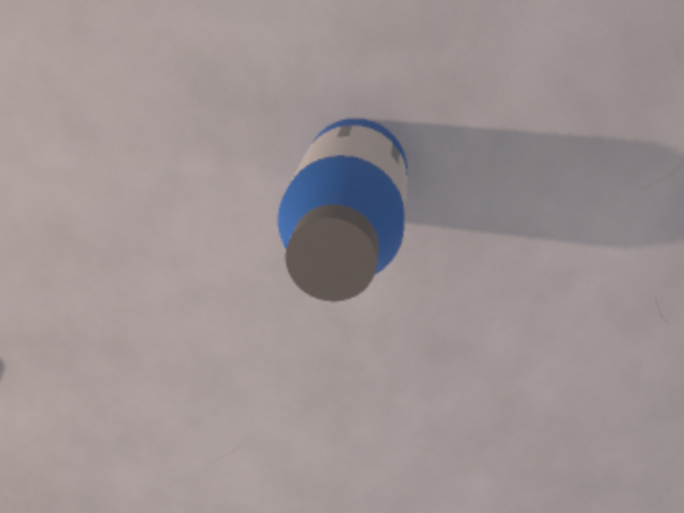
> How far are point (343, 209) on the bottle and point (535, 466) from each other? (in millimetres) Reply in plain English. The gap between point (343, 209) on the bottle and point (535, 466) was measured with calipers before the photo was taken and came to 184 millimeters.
No need to estimate: it's 184 millimeters.
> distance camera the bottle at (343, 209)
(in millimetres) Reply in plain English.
It's 179 millimeters away.
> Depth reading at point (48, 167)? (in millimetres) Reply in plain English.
It's 265 millimeters away.
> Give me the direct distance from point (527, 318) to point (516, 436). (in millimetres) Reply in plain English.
Straight line: 60 millimeters.
